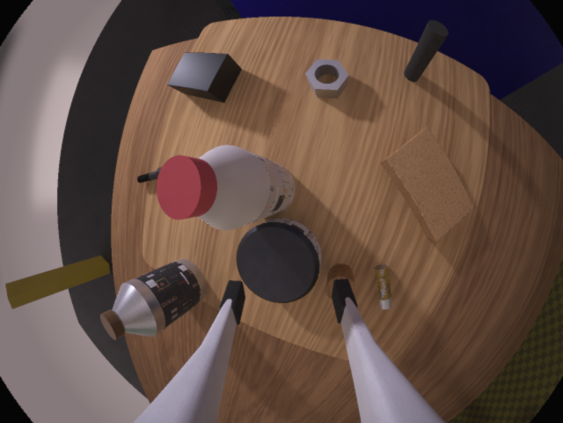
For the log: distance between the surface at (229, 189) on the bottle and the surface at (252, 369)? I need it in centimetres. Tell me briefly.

Just about 31.1 centimetres.

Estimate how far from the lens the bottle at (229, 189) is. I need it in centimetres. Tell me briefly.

Estimated at 10.1 centimetres.

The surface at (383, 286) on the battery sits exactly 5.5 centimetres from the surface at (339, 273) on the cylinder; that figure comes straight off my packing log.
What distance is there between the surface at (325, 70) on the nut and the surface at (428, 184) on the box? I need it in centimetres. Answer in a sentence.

It comes to 15.6 centimetres.

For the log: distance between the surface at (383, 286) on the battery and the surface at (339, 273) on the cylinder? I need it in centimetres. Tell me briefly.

Straight line: 5.5 centimetres.

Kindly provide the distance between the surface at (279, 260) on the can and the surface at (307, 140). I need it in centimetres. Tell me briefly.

Straight line: 12.3 centimetres.

